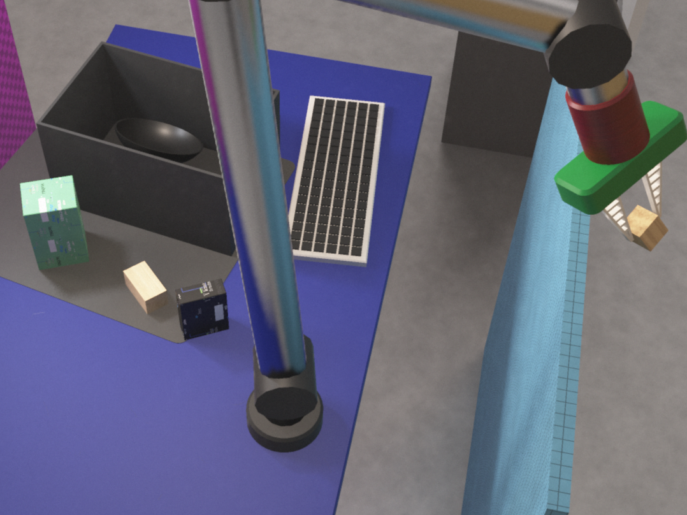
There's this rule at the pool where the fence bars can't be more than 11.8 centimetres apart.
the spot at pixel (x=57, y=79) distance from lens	304.5 centimetres.
